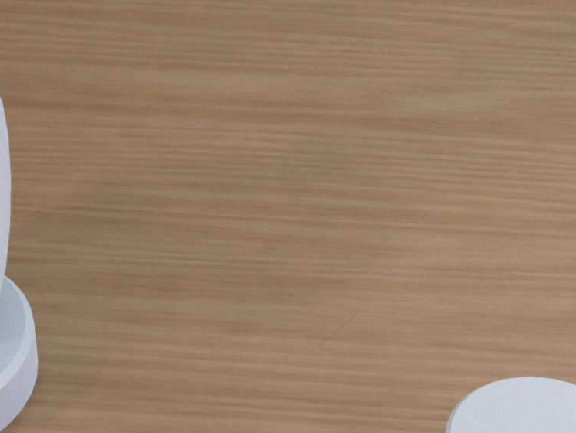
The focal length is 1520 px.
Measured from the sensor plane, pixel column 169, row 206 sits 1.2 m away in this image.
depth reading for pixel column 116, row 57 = 1.38 m
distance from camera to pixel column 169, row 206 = 1.2 m
